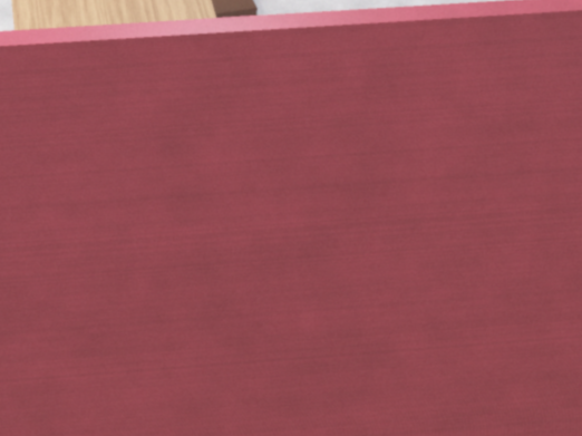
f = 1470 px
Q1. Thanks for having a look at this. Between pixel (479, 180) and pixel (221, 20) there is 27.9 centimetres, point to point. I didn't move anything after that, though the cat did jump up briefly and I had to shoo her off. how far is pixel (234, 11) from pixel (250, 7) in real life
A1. 2.4 centimetres

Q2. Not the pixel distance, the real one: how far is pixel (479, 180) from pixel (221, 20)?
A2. 27.9 centimetres

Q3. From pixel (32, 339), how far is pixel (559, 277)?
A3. 48.5 centimetres

